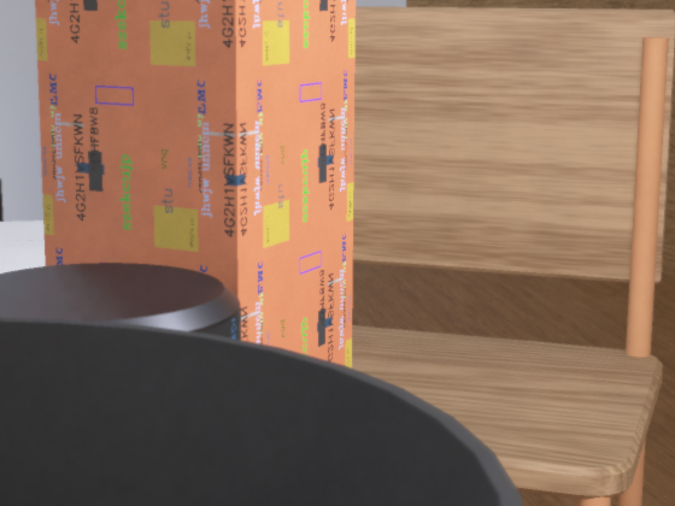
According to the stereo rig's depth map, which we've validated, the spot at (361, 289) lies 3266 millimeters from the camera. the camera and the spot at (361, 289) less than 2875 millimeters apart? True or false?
False.

